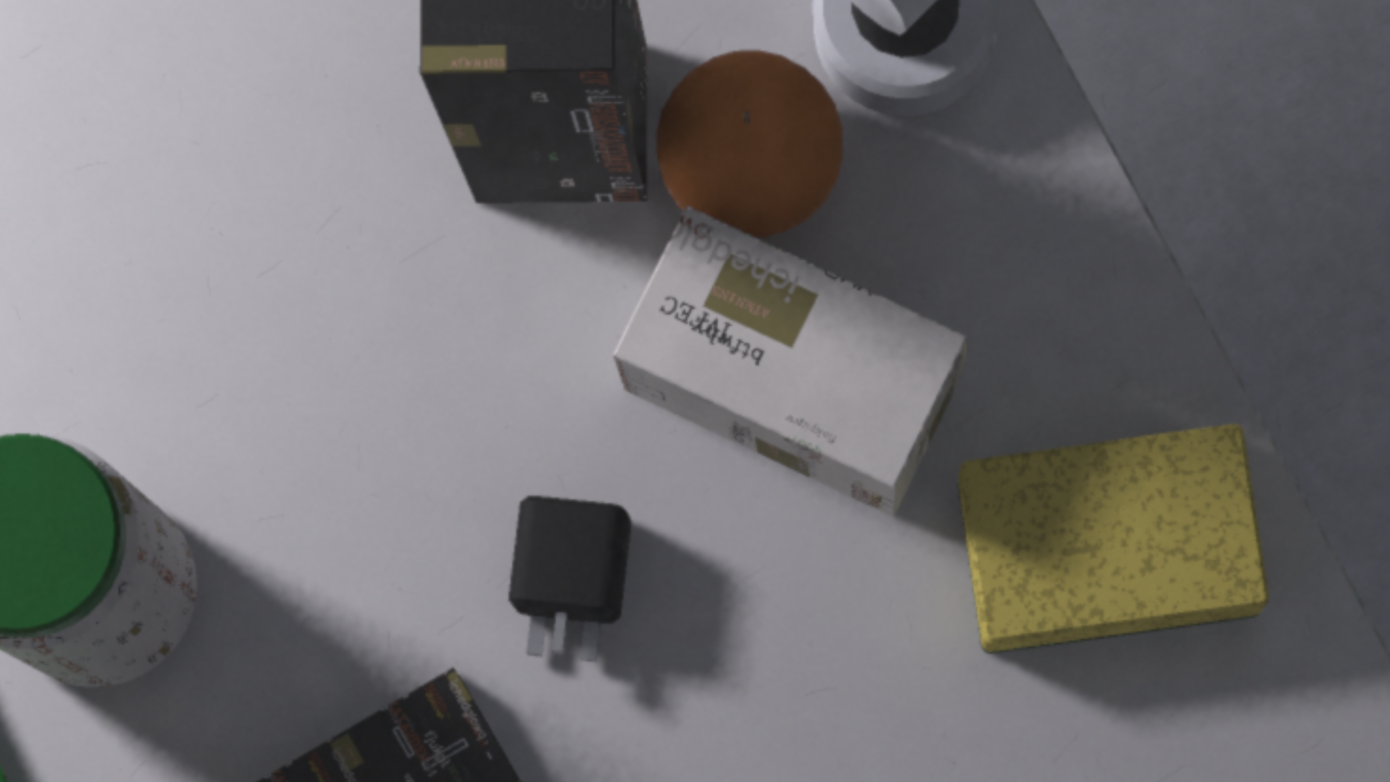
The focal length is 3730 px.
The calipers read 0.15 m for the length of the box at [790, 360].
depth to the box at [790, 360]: 1.73 m
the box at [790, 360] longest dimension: 0.15 m
